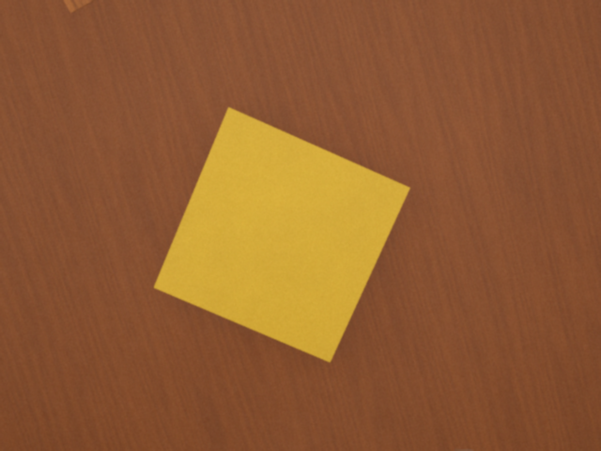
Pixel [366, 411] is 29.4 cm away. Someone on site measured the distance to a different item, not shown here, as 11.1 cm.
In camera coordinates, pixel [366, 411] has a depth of 29.4 cm.
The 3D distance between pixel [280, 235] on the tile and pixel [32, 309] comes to 16 cm.
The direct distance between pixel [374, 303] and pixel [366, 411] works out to 6.9 cm.
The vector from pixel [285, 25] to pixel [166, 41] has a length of 6.9 cm.
